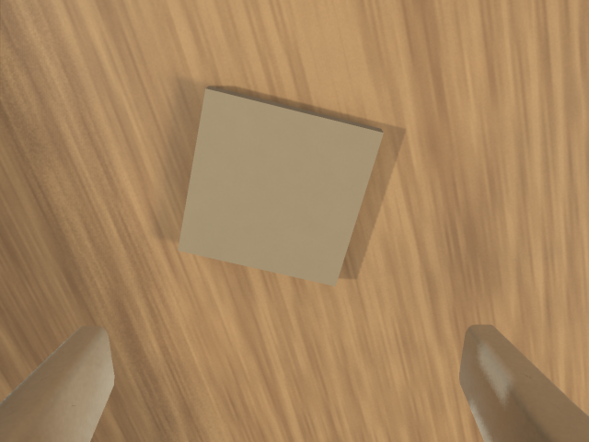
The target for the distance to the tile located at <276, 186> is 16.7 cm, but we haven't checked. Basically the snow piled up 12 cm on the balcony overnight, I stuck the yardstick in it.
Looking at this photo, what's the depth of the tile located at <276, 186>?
18 cm, roughly.

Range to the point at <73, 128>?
Roughly 18.1 cm.

